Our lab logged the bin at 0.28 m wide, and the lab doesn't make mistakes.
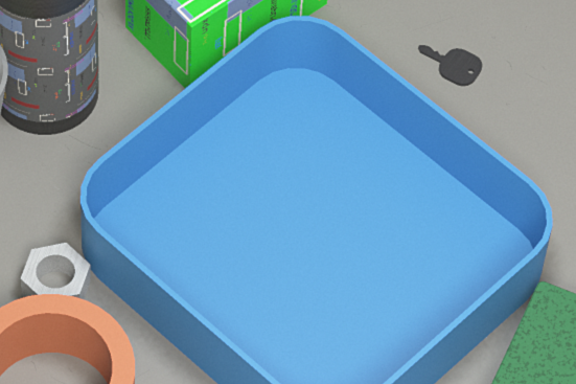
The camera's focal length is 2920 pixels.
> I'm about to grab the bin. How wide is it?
0.28 m
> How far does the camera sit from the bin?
About 2.12 m
